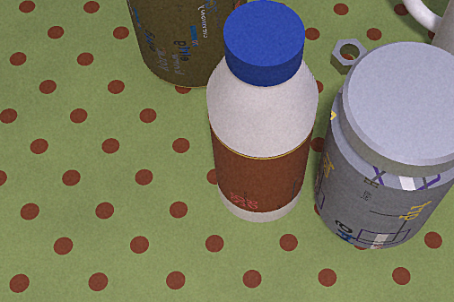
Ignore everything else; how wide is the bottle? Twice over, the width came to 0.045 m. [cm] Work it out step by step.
Actual size ≈ 4.5 cm (your figure)
No estimate is needed, so the answer is 4.5 cm.
